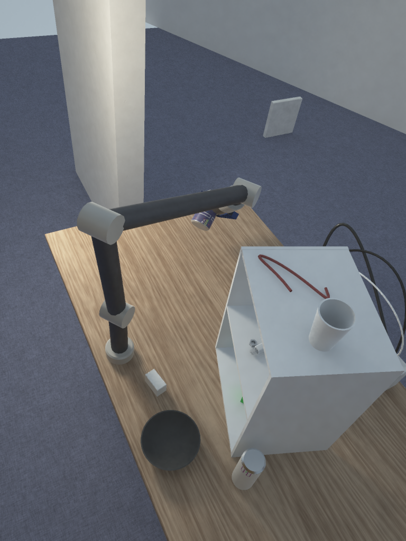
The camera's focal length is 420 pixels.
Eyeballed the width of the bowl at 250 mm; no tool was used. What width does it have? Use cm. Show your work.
Distance ≈ 100.4 cm
Edges: (140, 440), (200, 440)
Apparent size = 200 - 140 = 60 px
Actual size = distance × apparent size / focal length = 100.4 × 60 / 420 = 14.3 cm
